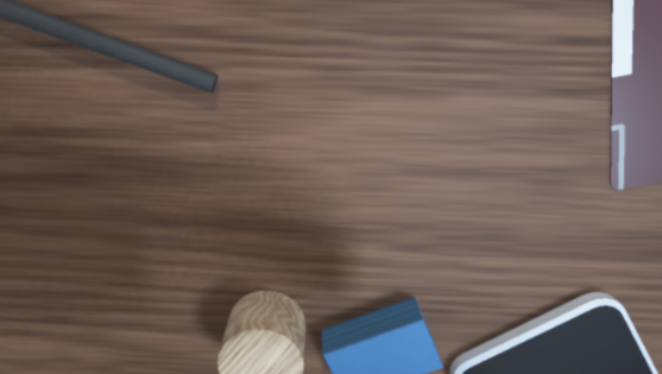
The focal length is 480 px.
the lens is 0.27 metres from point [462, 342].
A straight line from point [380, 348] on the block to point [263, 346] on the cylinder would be 0.06 metres long.
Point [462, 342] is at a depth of 0.27 metres.
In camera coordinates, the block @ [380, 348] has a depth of 0.244 metres.
